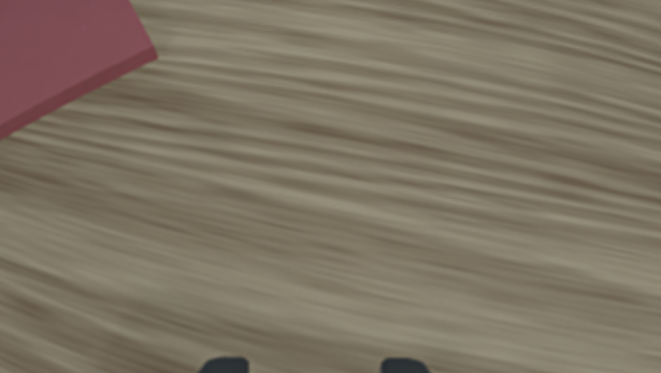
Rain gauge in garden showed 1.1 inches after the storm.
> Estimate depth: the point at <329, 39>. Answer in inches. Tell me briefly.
About 7 inches from the camera.
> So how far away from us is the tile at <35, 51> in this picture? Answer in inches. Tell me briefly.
Looks like 7 inches.
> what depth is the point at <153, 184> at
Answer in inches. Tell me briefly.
Approximately 6 inches.
